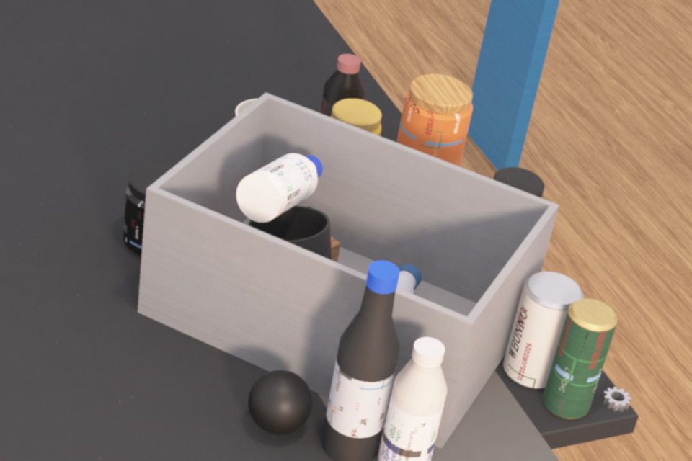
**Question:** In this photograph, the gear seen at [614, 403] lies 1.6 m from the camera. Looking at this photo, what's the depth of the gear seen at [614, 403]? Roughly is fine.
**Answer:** 1.6 m

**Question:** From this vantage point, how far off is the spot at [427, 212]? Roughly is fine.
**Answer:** 1.7 m

